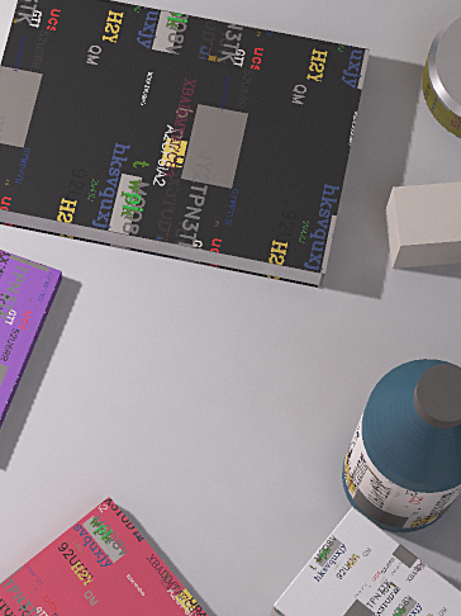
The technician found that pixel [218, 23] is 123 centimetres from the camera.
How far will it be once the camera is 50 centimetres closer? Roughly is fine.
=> That would be 73 centimetres.
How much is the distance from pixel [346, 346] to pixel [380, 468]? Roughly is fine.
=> Taking depth into account, pixel [346, 346] and pixel [380, 468] are 18 centimetres apart.
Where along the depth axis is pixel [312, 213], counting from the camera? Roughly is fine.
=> The z-distance from the camera to pixel [312, 213] is 118 centimetres.
